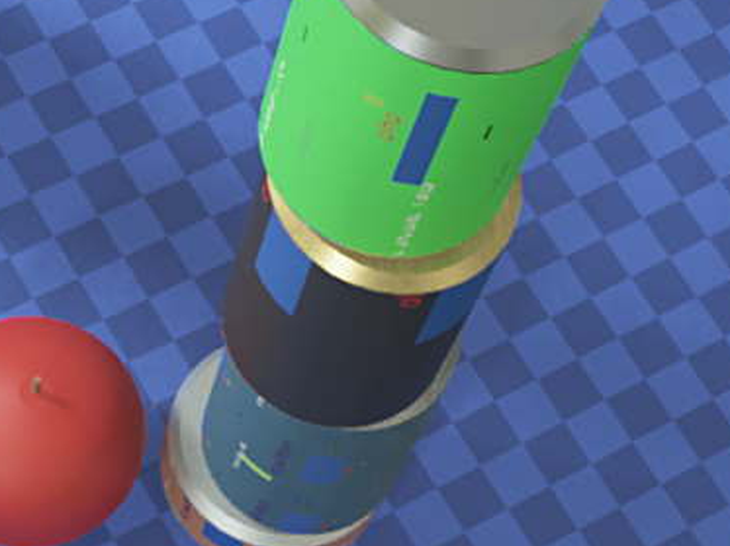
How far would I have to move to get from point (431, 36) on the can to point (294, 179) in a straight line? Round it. Approx. 9 cm
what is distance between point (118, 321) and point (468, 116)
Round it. Approx. 36 cm
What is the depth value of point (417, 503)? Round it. Approx. 91 cm
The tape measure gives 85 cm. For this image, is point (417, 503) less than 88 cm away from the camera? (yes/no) Yes
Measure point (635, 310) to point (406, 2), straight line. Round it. Approx. 39 cm
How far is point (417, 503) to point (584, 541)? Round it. Approx. 6 cm
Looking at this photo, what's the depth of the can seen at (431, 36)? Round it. Approx. 53 cm
